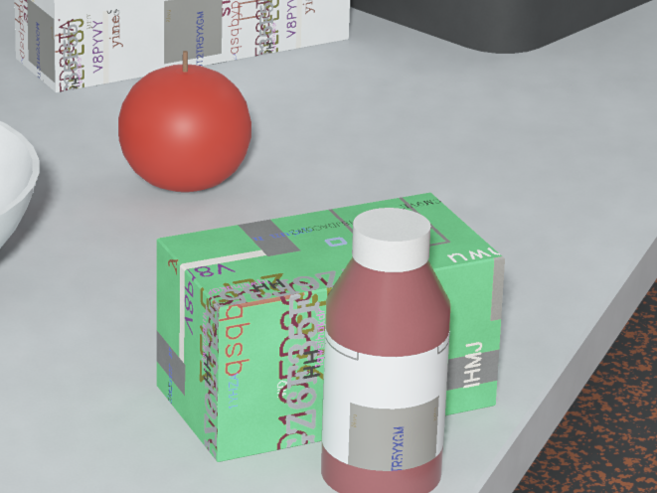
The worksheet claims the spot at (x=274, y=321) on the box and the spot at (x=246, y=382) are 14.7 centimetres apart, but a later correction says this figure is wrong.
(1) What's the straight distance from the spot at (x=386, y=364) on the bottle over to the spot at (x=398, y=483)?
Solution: 5.4 centimetres
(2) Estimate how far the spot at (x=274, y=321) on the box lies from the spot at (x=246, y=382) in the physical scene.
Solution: 2.8 centimetres
